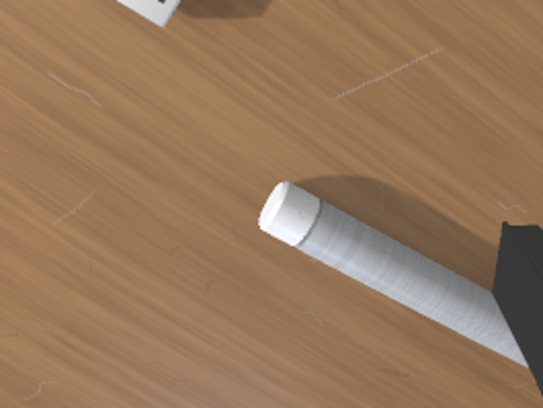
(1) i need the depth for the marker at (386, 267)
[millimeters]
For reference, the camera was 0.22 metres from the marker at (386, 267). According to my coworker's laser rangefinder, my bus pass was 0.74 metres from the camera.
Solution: 220
